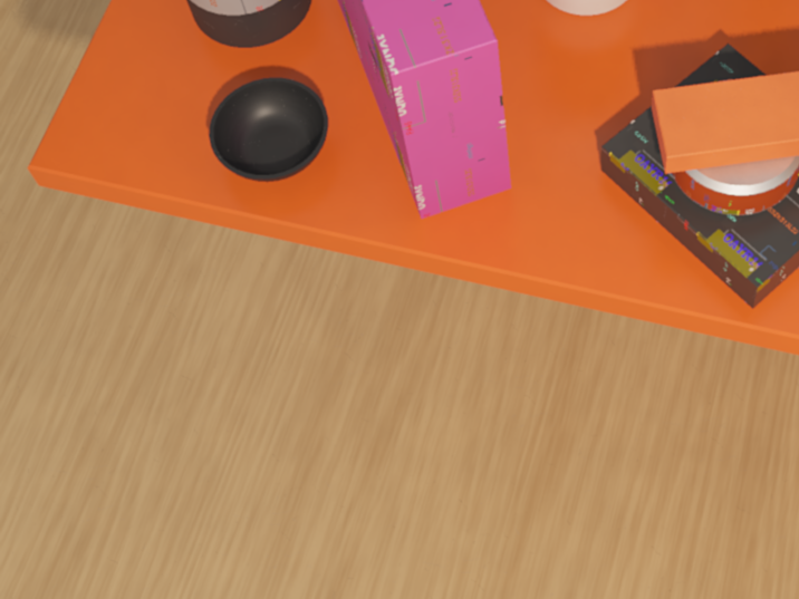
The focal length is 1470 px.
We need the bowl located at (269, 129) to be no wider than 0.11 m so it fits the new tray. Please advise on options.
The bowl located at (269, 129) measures 0.077 m across.
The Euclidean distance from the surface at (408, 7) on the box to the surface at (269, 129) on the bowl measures 0.205 m.
